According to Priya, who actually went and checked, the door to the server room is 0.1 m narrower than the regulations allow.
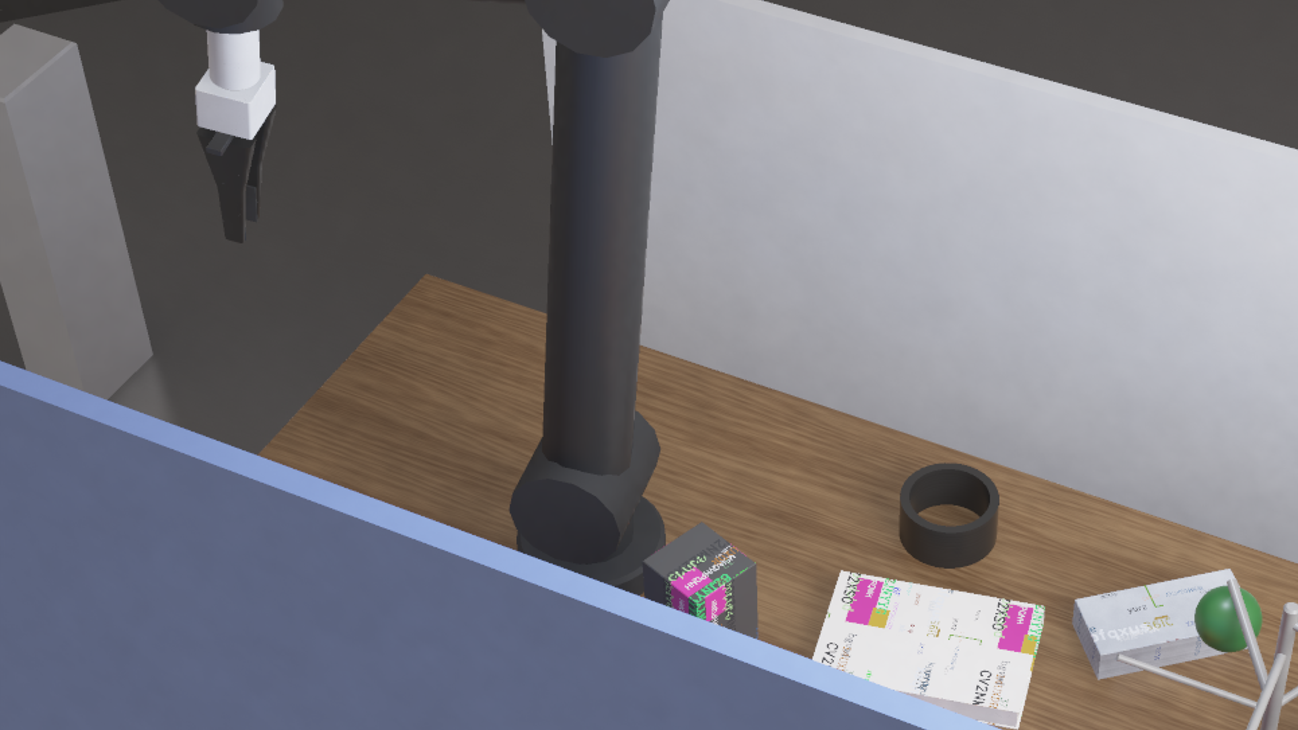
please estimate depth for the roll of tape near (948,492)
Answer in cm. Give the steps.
True size ~ 9.0 cm
Endpoints: (901, 513), (997, 517)
Apparent size = sqrt((997 - 901)**2 + (517 - 513)**2) = 96 px
Focal length ~ 2550 px
Distance = focal length * true size / apparent size = 2550 * 9.0 / 96 = 239.1 cm
